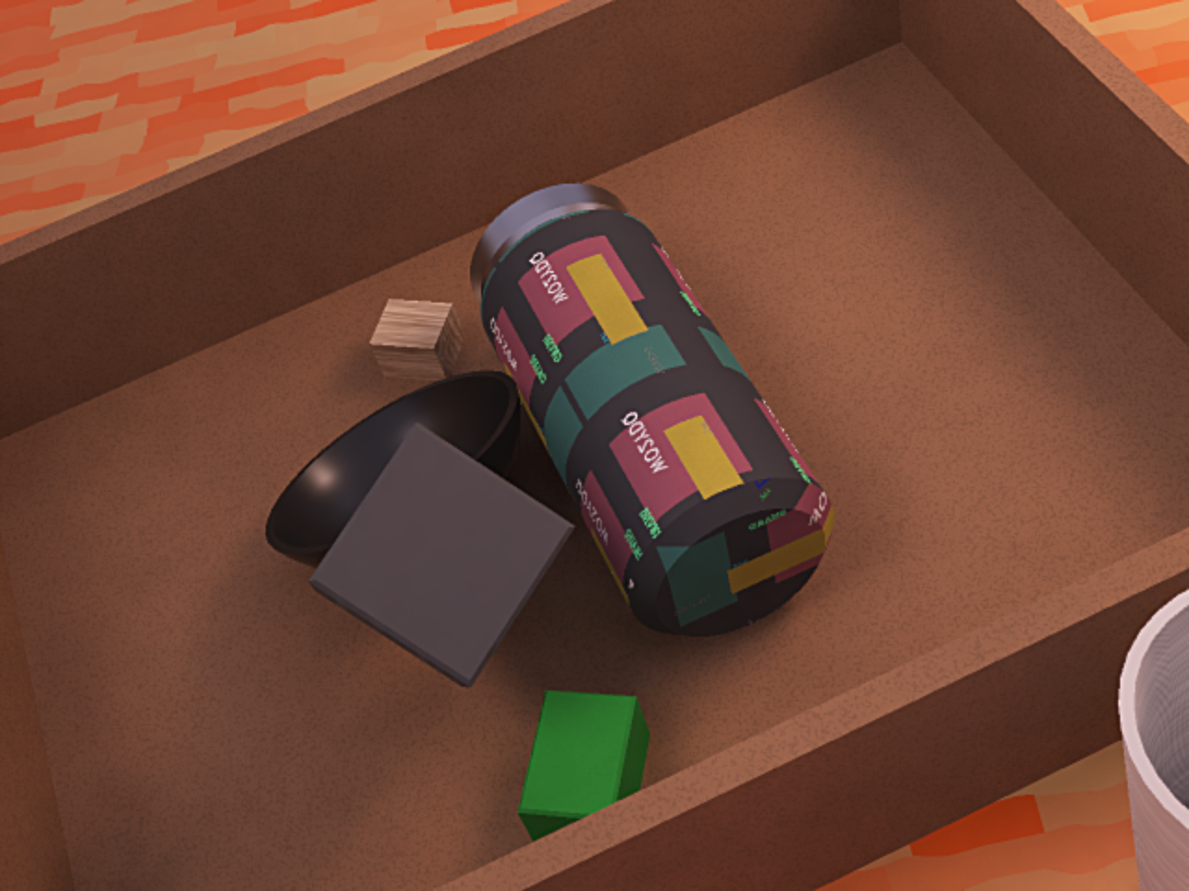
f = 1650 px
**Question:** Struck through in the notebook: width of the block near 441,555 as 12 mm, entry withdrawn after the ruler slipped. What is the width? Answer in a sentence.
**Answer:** The block near 441,555 measures 49 mm across.

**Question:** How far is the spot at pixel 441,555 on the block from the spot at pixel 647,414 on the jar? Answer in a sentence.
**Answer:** Between the spot at pixel 441,555 on the block and the spot at pixel 647,414 on the jar, the distance is 78 mm.

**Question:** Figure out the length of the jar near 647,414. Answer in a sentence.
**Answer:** The span of the jar near 647,414 along its longest direction is 157 mm.

